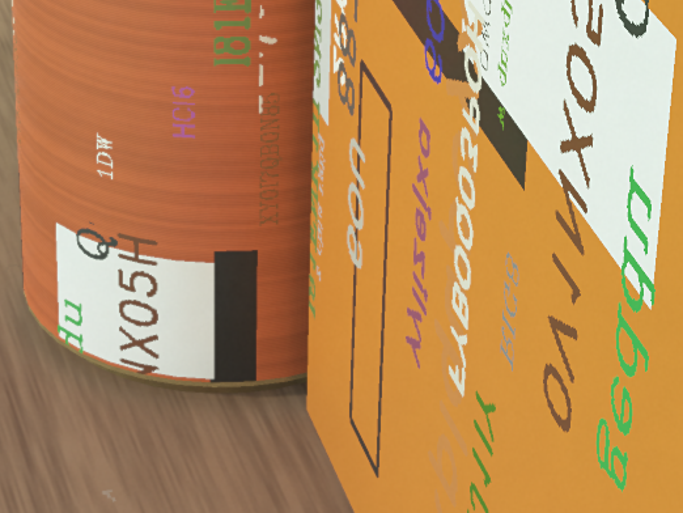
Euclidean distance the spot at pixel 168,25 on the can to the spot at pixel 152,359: 6.5 centimeters
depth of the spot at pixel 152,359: 44.2 centimeters
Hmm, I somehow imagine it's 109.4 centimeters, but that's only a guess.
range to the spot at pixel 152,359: 44.2 centimeters
